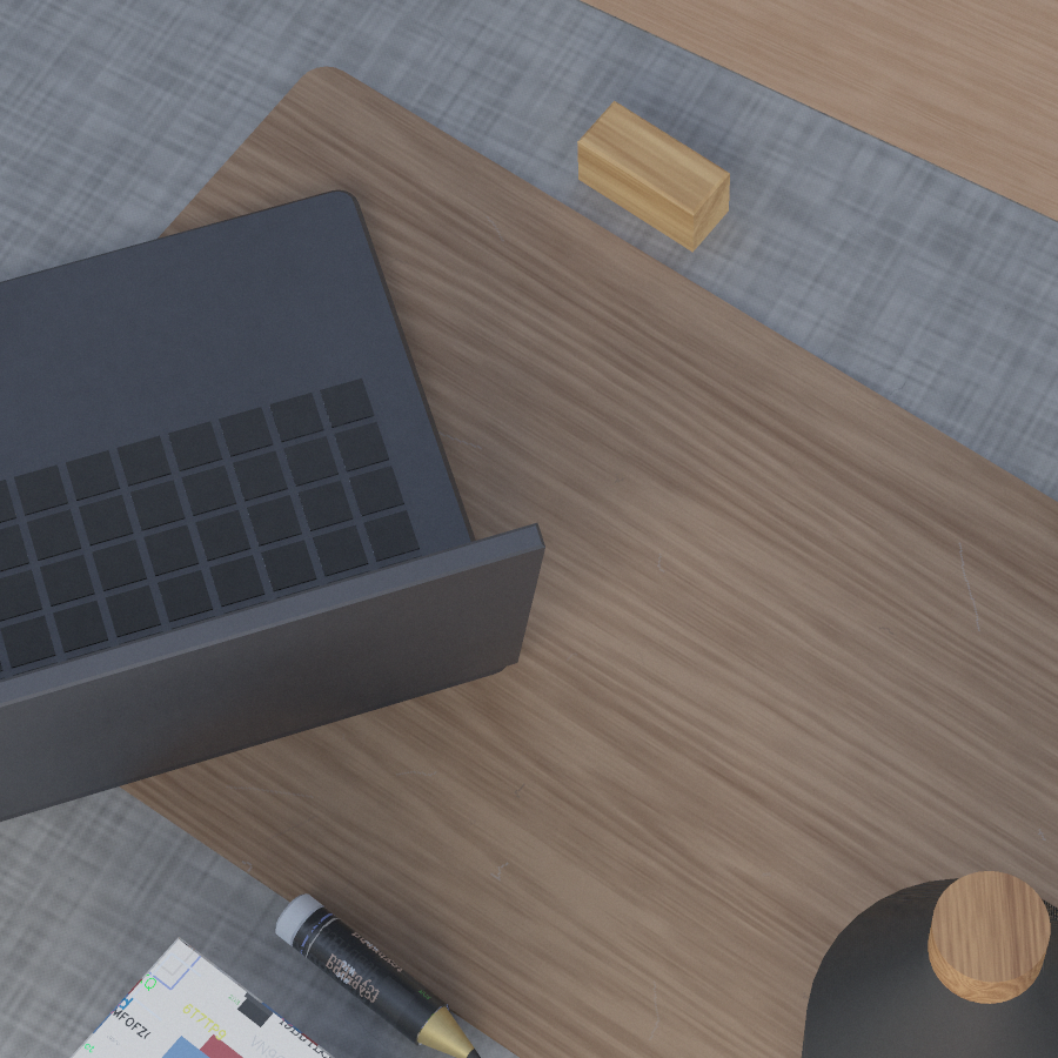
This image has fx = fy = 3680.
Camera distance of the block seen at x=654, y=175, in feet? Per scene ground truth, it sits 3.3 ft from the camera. 3.3 ft
